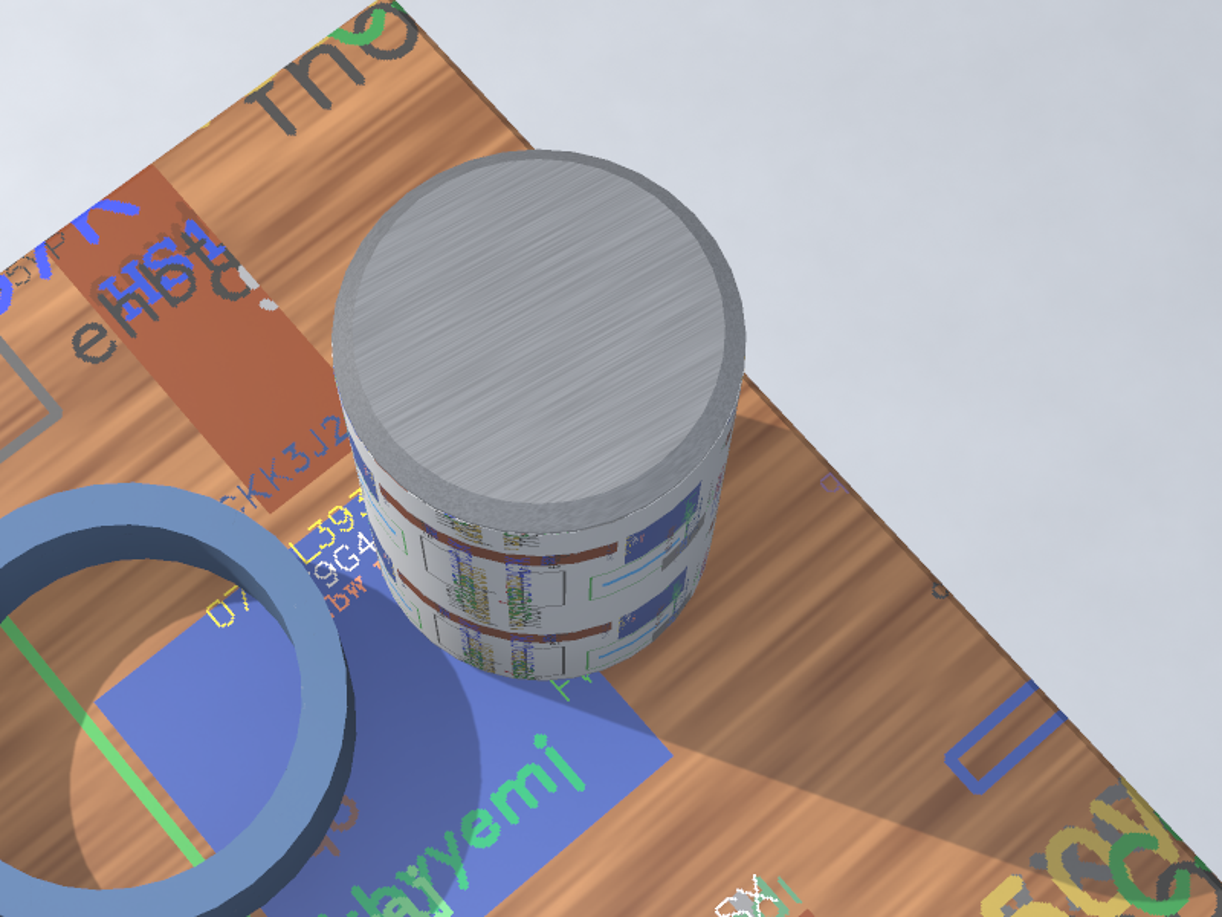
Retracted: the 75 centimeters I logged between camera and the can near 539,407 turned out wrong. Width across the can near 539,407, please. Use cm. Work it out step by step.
Depth ~ 43.7 cm
Edge pixels: (355, 458), (744, 366)
Apparent size = sqrt((744 - 355)**2 + (458 - 366)**2) = 400 px
Focal length ~ 2450 px
Physical size = depth * apparent size / focal length = 43.7 * 400 / 2450 = 7.1 cm
